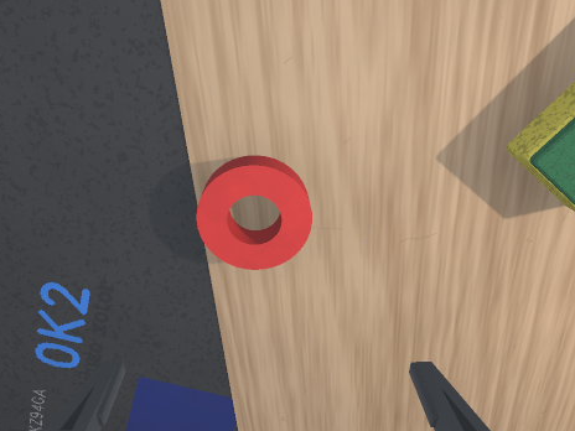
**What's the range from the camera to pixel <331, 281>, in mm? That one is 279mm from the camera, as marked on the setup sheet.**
279 mm

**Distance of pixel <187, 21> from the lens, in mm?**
around 208 mm

